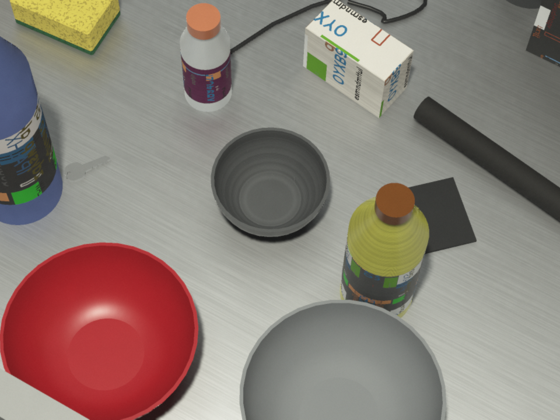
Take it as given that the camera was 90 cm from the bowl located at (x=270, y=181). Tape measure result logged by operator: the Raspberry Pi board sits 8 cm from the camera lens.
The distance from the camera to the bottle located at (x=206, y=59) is 87 cm.
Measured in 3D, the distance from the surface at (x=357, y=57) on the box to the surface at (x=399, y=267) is 19 cm.
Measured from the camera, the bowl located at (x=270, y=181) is 90 cm away.
